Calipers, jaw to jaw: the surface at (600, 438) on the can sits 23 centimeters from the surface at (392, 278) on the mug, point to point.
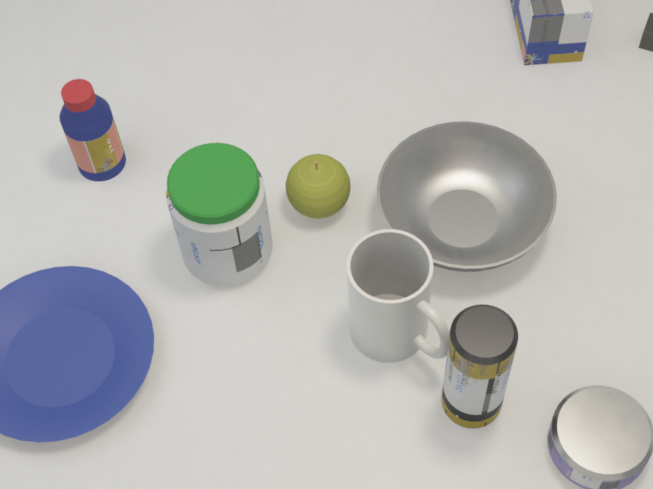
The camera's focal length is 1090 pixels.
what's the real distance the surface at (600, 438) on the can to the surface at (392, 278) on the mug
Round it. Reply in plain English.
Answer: Straight-line distance, the surface at (600, 438) on the can to the surface at (392, 278) on the mug: 23 centimeters.
